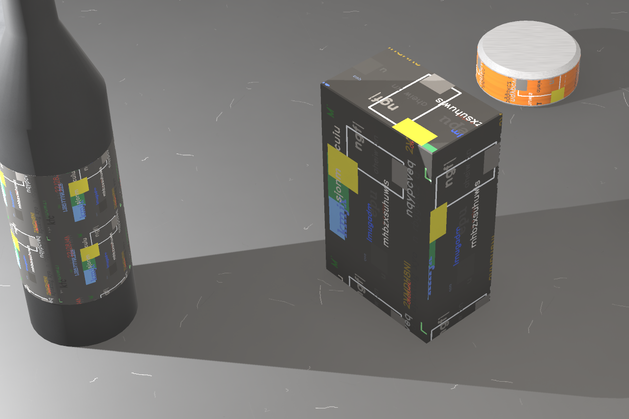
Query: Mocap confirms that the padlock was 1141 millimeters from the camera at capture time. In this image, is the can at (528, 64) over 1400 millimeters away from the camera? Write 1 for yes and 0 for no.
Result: 0
